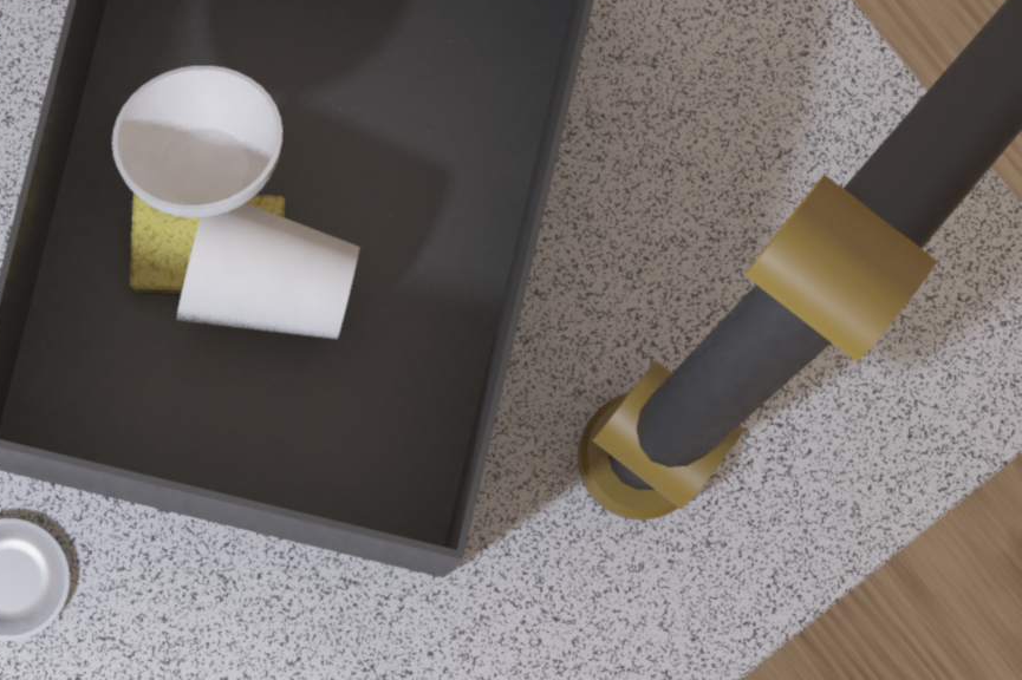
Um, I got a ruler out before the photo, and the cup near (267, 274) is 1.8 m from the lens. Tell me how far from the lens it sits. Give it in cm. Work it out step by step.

Depth = 180.0 cm, as given
Answer: 180.0 cm
